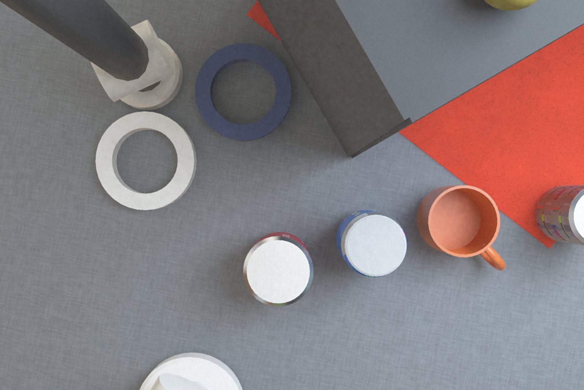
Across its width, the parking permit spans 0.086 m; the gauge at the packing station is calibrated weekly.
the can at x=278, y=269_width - 0.074 m
